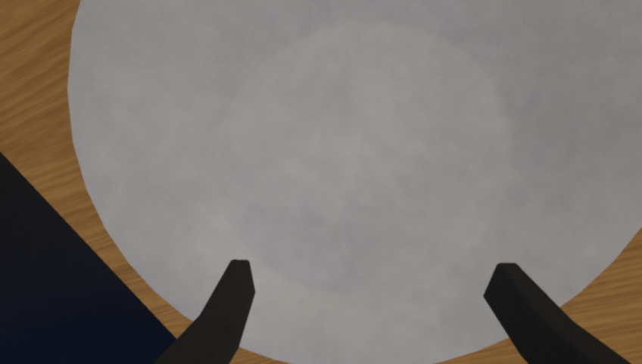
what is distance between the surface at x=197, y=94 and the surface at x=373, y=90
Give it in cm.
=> approx. 7.5 cm
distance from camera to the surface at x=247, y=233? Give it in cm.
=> approx. 14.1 cm
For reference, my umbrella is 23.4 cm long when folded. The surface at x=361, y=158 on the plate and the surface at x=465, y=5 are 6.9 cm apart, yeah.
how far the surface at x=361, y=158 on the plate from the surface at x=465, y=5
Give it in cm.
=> 6.9 cm
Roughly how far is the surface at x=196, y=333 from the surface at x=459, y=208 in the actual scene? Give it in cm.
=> approx. 12.6 cm
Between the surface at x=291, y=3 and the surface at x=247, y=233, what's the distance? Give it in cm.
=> approx. 11.2 cm
